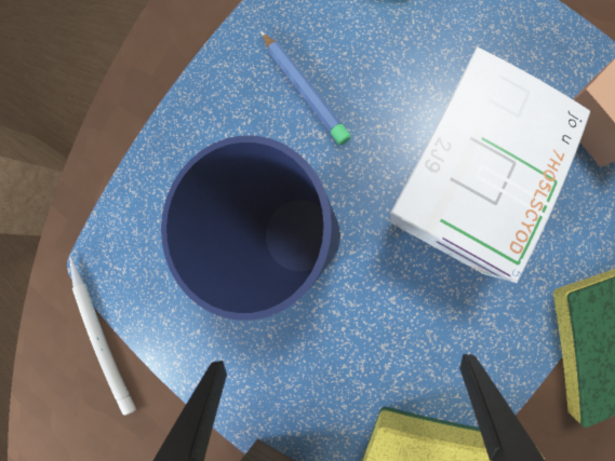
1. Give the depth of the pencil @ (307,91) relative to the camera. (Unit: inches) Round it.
10
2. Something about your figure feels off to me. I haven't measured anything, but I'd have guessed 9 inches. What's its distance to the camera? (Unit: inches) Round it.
10
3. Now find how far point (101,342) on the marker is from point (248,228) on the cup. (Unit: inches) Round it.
7
